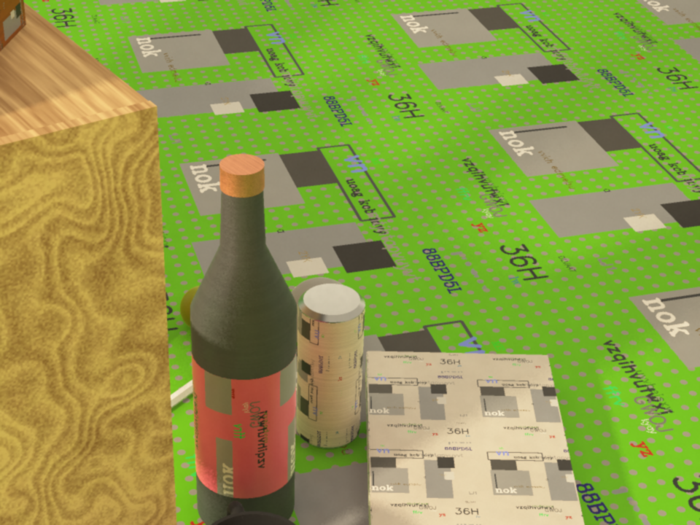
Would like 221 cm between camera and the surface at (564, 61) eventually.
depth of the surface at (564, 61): 183 cm.
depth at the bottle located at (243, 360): 96 cm.
